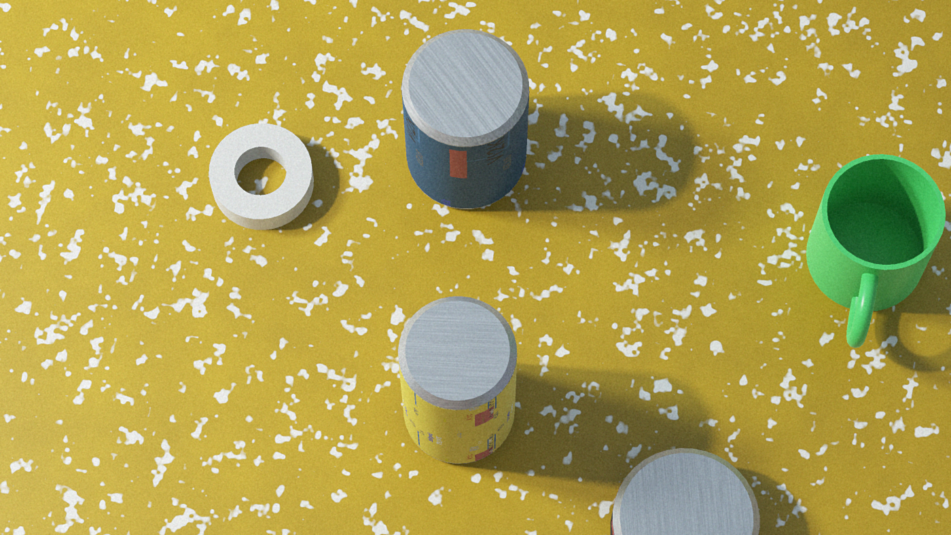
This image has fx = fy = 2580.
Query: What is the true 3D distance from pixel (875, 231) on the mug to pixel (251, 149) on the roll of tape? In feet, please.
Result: 1.3
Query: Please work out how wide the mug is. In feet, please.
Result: 0.2
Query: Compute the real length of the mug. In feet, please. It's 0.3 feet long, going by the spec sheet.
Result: 0.3
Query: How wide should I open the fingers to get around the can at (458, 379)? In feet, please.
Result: 0.2
